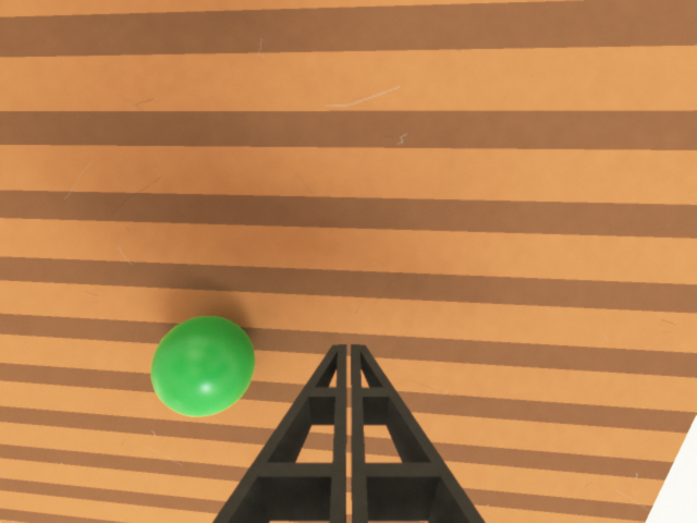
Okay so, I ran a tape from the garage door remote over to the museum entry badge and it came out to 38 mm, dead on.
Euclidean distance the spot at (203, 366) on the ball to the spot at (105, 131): 77 mm
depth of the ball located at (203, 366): 103 mm
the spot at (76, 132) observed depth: 110 mm
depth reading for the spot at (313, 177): 108 mm
